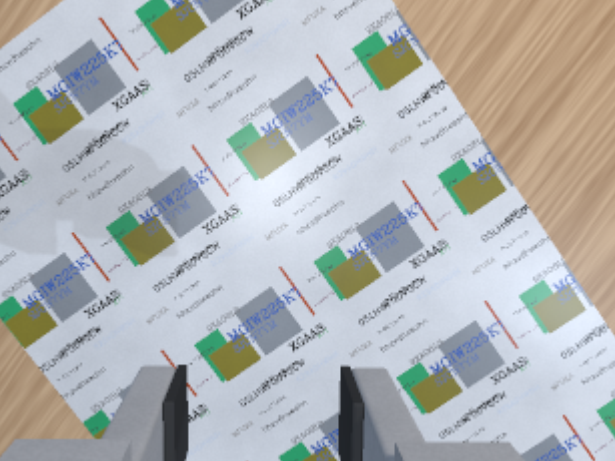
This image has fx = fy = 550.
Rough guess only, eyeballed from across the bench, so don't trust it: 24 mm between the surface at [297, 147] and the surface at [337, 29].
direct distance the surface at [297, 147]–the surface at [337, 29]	50 mm
